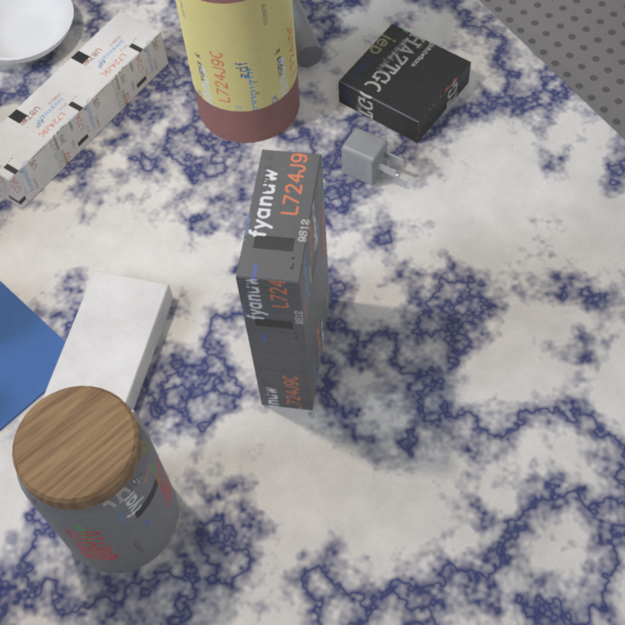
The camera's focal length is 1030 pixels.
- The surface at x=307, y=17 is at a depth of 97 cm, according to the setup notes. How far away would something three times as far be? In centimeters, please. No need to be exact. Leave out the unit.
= 291
